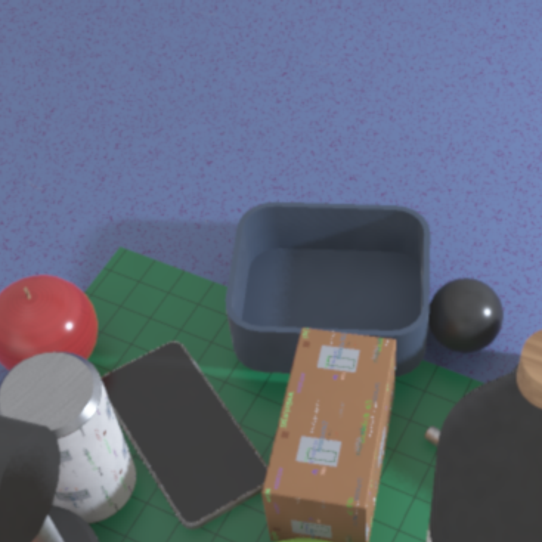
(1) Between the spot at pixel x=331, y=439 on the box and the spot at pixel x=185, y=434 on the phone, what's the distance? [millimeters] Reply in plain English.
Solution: approx 132 mm
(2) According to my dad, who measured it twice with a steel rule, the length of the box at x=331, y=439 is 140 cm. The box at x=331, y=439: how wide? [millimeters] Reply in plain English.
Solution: Somewhere near 69 mm.
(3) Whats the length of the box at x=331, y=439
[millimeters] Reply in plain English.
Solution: It looks closer to 140 mm, so I'd double-check that 140 cm.
